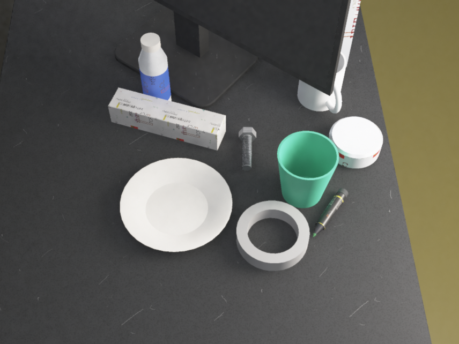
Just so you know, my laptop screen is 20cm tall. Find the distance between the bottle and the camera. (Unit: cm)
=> Roughly 105 centimeters.
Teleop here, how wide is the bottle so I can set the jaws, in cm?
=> 4.4 centimeters wide.
